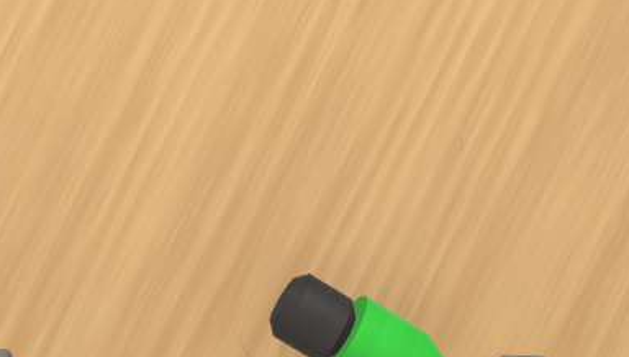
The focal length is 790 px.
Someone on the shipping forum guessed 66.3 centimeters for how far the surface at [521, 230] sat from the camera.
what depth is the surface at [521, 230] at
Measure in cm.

17.2

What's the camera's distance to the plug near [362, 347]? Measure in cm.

15.1

